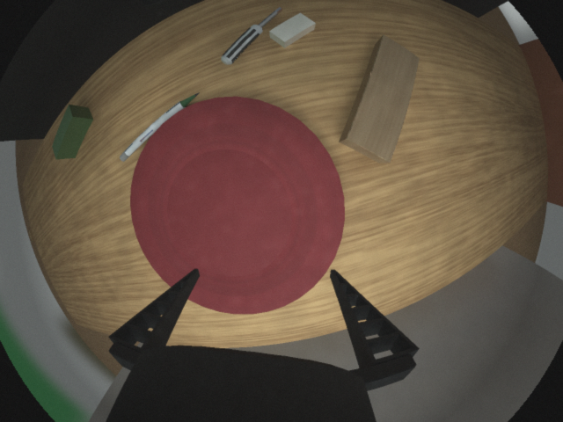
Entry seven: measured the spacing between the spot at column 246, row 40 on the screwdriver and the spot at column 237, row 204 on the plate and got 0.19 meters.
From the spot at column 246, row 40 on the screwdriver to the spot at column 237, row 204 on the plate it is 0.19 meters.
